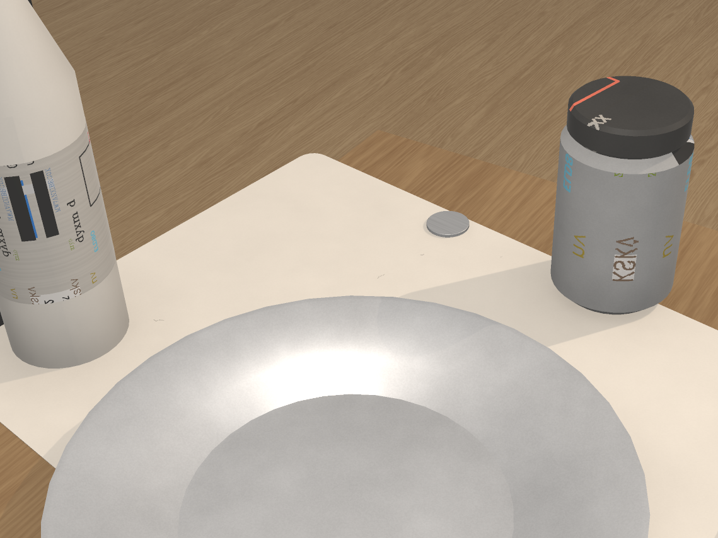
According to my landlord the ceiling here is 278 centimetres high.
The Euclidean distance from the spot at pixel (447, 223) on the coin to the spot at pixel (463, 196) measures 3 centimetres.
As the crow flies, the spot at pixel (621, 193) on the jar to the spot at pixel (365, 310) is 13 centimetres.
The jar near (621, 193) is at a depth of 50 centimetres.
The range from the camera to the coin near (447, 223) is 61 centimetres.
